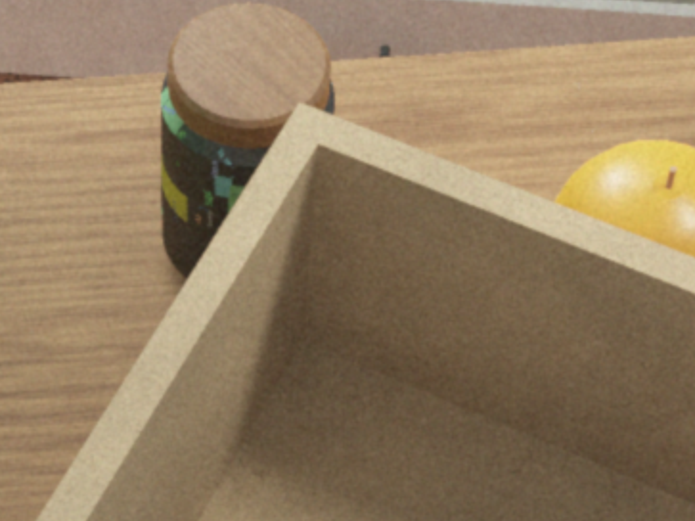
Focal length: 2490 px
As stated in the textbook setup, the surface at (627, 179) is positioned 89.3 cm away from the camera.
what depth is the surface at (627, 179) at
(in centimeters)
89.3 cm

